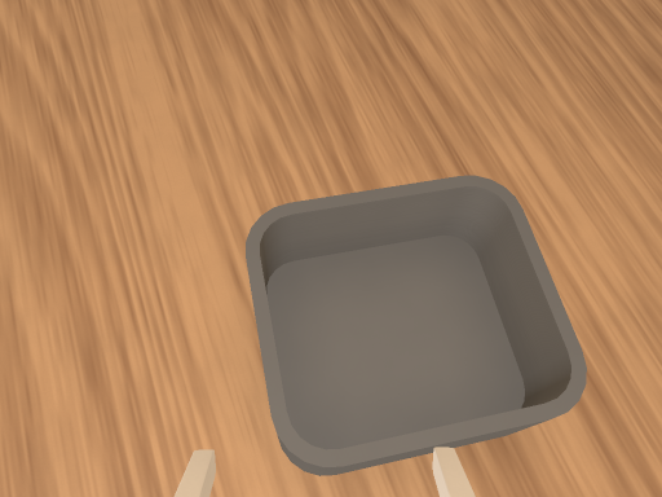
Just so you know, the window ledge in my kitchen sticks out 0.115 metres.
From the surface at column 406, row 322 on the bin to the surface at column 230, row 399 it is 0.111 metres.
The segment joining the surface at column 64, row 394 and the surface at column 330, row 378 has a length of 0.147 metres.
